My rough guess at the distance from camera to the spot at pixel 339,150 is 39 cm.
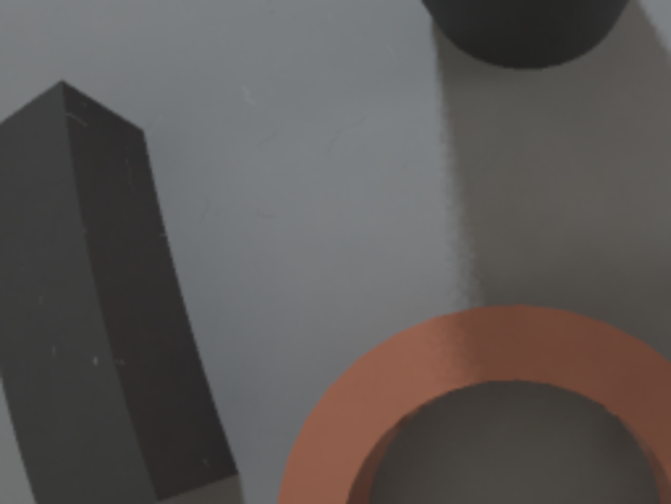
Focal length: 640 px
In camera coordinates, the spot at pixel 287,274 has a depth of 17.4 cm.
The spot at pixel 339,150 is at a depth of 17.6 cm.
